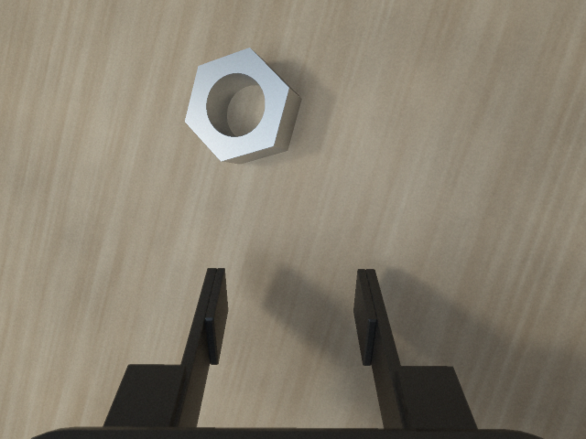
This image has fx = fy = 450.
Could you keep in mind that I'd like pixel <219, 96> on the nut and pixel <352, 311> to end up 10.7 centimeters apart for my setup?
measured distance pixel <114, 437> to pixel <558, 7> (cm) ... 15.9
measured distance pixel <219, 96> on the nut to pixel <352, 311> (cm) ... 8.7
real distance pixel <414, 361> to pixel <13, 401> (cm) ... 17.2
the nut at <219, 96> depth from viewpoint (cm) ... 15.4
